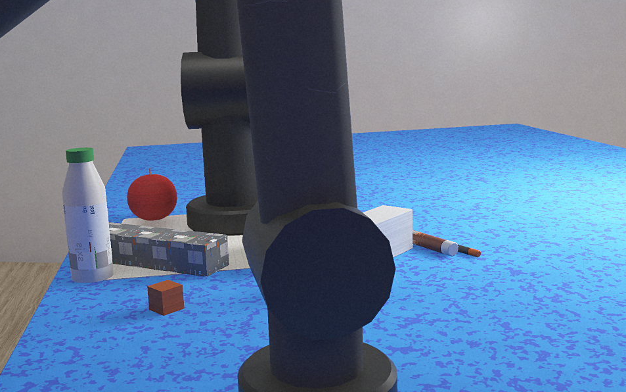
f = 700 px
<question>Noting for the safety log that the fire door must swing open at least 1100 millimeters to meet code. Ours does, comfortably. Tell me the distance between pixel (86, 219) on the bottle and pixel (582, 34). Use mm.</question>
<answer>Straight line: 2854 millimeters.</answer>
